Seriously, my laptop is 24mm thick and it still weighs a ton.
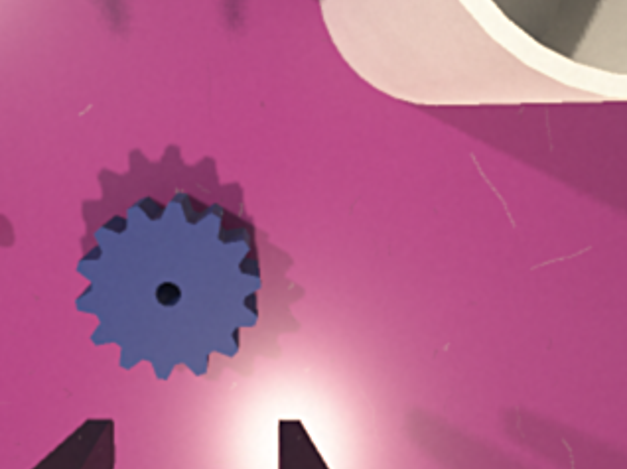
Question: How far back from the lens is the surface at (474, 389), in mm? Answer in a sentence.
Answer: The scene depth at the surface at (474, 389) is 203 millimeters.

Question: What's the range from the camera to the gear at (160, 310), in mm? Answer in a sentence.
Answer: The scene depth at the gear at (160, 310) is 166 millimeters.

